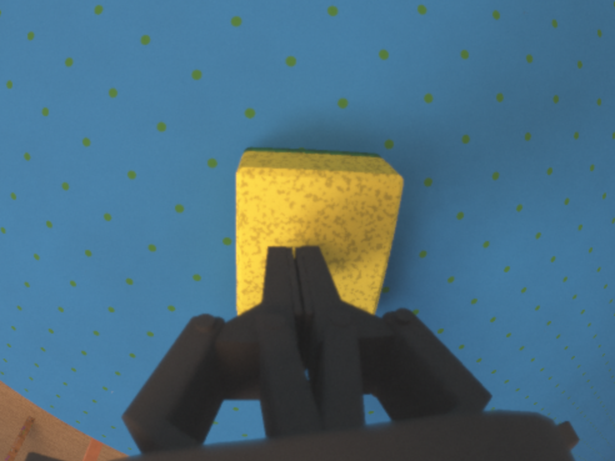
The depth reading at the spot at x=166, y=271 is 161 millimeters.
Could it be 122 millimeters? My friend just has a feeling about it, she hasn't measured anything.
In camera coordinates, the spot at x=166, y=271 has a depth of 161 millimeters.
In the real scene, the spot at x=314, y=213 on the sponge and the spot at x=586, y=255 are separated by 194 millimeters, point to point.
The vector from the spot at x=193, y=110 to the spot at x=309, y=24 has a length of 57 millimeters.
